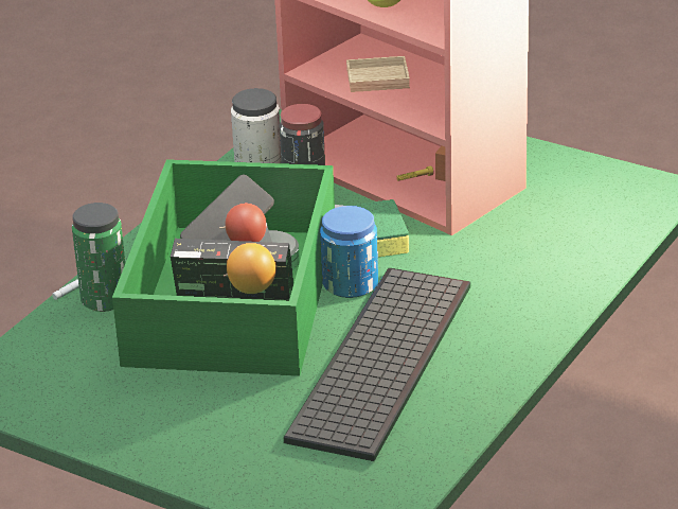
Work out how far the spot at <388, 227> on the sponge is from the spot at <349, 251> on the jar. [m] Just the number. 0.16
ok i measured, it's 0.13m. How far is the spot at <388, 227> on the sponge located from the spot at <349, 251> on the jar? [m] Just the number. 0.13
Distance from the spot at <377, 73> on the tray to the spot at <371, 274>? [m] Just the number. 0.33
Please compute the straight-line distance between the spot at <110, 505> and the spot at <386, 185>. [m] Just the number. 0.91
